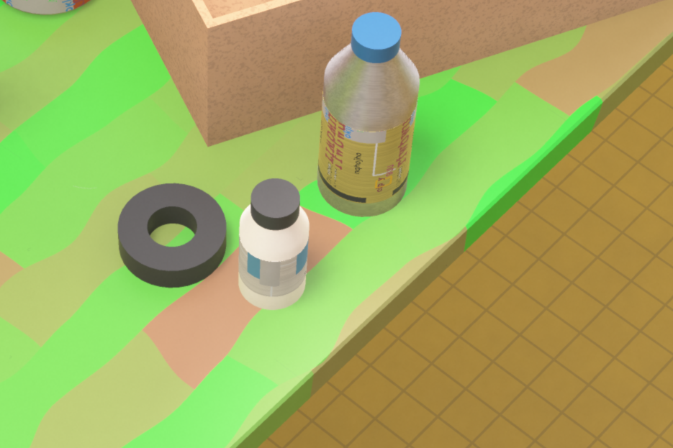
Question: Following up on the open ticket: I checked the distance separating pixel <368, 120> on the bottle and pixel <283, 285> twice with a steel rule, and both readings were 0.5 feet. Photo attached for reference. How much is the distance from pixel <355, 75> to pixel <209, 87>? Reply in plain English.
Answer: 0.5 feet

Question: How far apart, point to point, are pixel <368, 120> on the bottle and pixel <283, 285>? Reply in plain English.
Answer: 0.5 feet

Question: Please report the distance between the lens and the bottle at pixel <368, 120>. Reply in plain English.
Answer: 5.6 feet from the camera.

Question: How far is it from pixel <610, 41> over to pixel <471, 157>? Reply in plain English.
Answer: 0.6 feet

